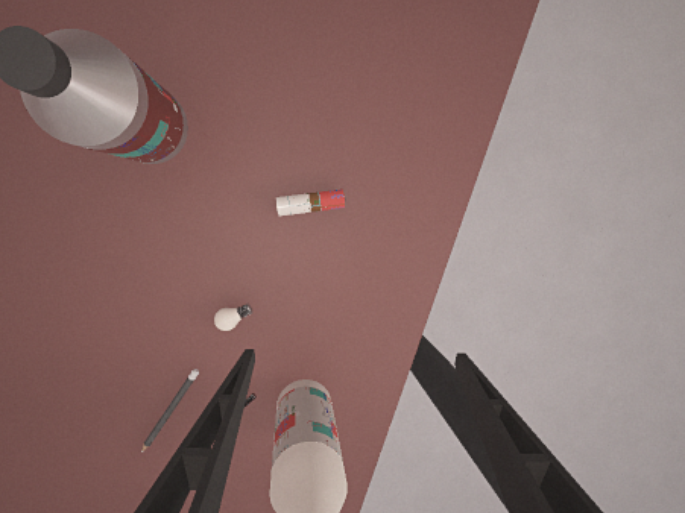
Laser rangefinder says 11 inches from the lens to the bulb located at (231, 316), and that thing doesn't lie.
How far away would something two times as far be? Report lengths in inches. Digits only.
22
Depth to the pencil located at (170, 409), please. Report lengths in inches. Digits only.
11.6
